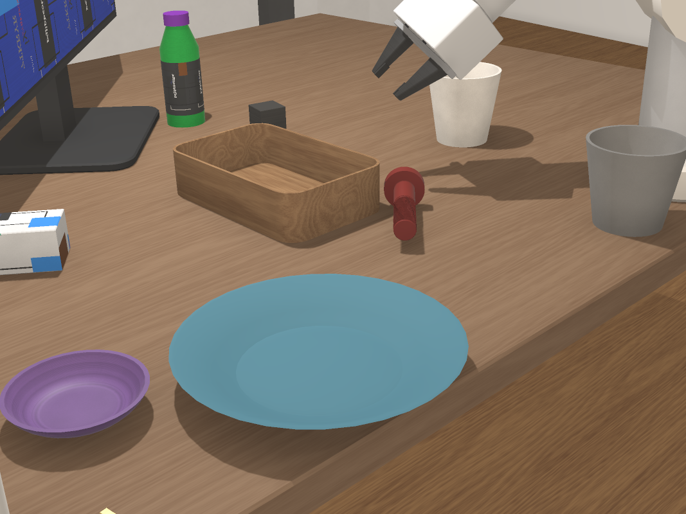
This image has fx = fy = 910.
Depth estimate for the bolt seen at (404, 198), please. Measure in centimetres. Approximately 80.6 centimeters
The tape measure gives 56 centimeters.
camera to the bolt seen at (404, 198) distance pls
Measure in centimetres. 56 centimeters
